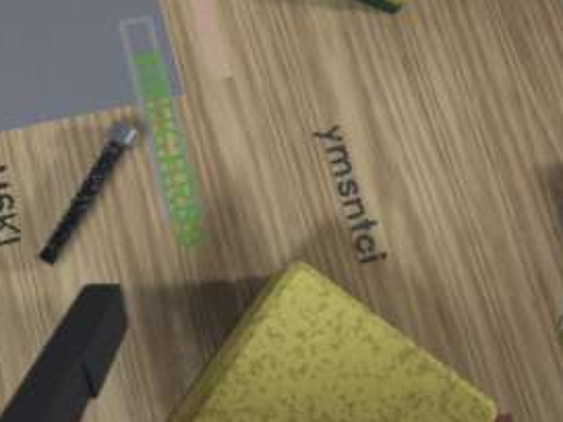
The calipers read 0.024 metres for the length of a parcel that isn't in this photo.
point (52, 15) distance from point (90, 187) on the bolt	0.056 metres
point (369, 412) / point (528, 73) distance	0.133 metres
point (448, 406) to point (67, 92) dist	0.136 metres
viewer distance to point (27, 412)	0.094 metres
